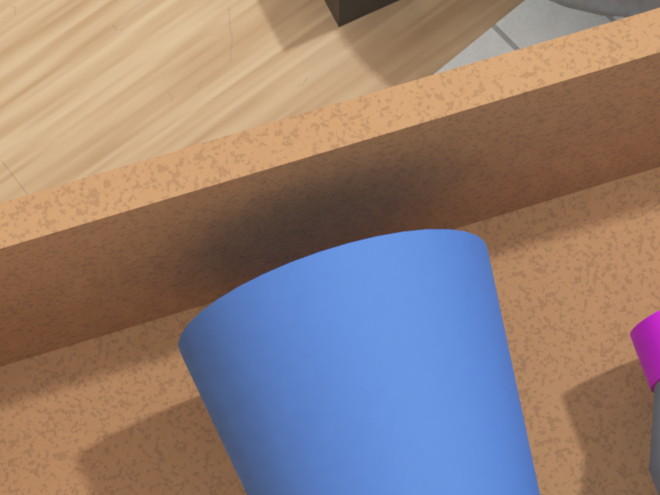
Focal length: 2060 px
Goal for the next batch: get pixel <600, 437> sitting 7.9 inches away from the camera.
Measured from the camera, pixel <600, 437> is 18.3 inches away.
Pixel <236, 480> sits 18.2 inches from the camera.
